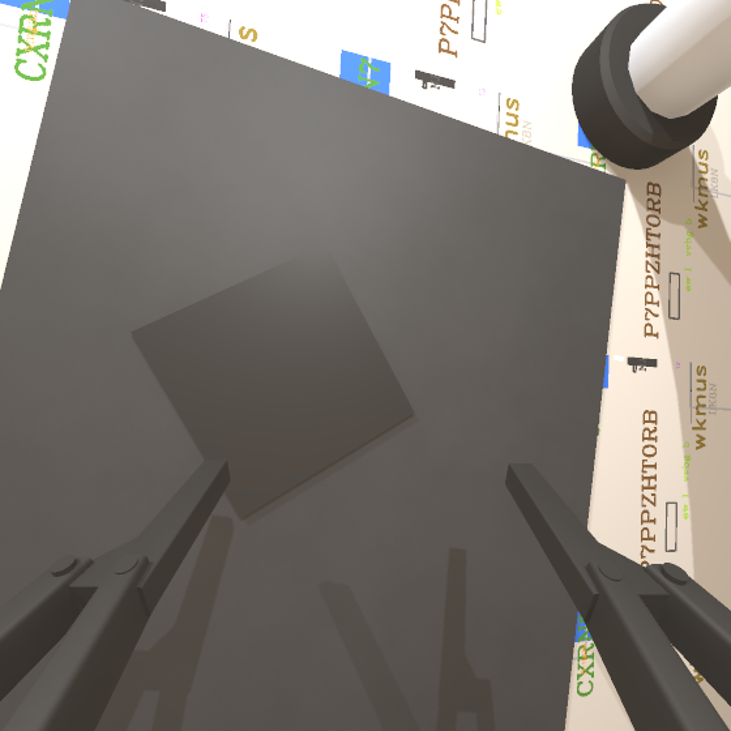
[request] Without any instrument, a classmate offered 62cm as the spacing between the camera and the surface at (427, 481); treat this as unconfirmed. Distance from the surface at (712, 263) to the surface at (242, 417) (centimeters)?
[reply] 32.6cm
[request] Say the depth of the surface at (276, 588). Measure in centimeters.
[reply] 15.6cm
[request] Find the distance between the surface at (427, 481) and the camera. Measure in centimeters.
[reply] 17.4cm
